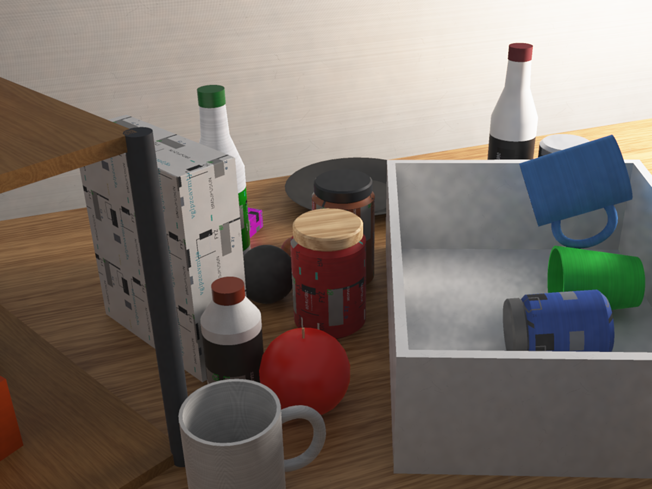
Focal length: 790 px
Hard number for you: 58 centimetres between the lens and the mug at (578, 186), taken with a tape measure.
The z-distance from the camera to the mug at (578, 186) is 58 centimetres.
